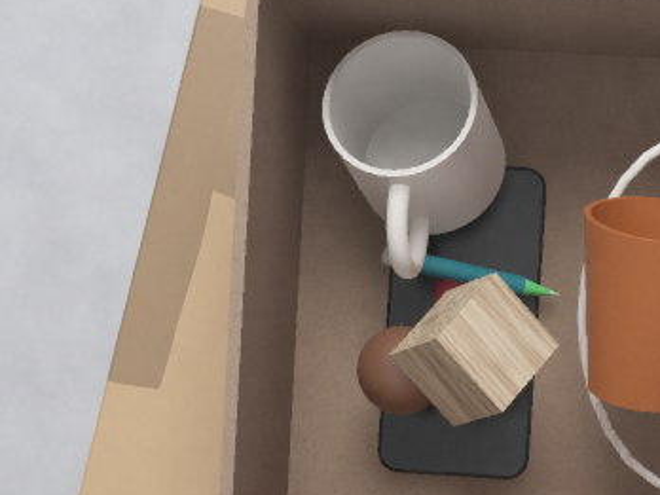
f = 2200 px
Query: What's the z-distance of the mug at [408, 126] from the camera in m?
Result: ~1.108 m
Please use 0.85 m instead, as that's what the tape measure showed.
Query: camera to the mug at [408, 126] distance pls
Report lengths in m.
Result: 0.85 m
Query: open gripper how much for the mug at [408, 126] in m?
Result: ~0.055 m
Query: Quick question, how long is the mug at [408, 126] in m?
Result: ~0.079 m
